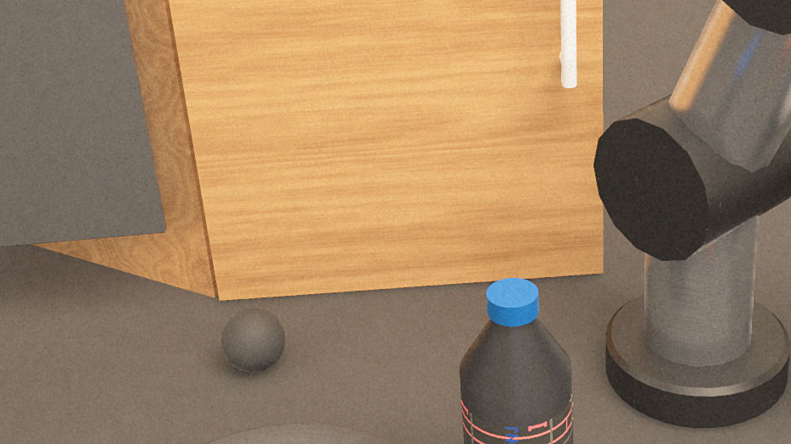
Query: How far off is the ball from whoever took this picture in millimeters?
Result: 955mm
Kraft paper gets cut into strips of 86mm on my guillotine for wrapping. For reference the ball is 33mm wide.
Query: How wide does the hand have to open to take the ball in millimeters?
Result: 33mm
